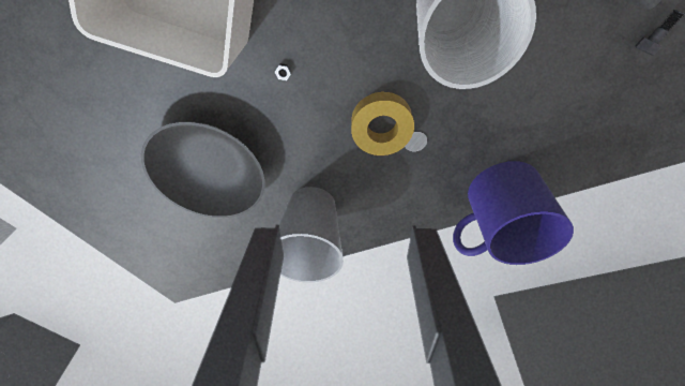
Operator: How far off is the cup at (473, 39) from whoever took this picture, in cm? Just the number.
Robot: 27
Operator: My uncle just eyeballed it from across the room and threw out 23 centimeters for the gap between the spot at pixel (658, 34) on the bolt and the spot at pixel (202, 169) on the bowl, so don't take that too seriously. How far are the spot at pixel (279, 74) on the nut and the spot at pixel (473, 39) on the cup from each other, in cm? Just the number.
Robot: 17
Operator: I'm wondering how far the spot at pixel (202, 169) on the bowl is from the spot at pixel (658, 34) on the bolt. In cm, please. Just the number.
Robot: 46
